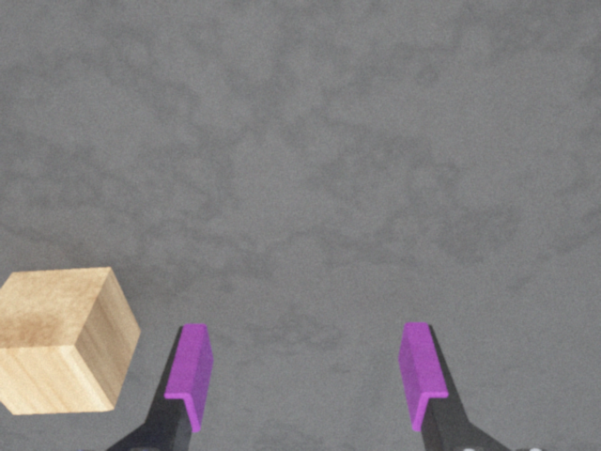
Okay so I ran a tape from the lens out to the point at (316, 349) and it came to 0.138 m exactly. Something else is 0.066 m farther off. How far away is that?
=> 0.204 m
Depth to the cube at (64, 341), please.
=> 0.096 m
